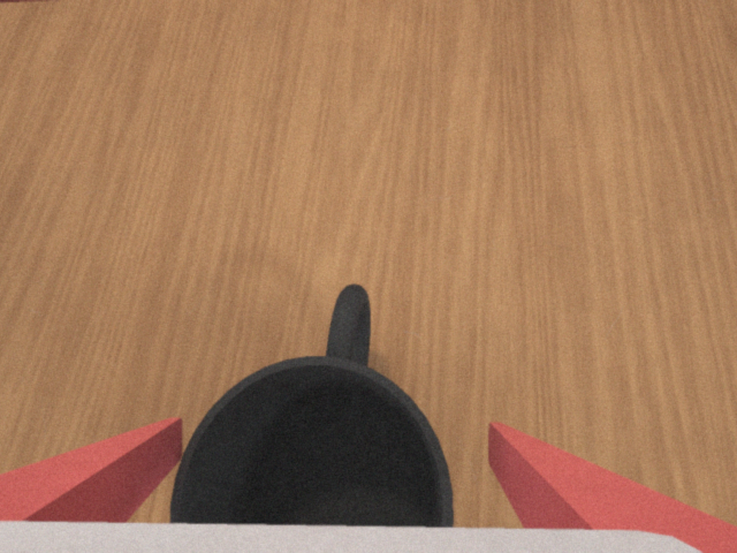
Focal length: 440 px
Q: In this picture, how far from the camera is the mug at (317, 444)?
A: 20.8 centimeters
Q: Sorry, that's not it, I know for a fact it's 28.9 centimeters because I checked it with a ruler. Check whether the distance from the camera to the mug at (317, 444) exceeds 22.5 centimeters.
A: Yes
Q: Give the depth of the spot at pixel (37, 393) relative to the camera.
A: 32.8 centimeters
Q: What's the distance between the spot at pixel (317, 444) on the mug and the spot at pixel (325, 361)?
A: 11.2 centimeters
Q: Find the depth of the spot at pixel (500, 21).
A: 41.4 centimeters
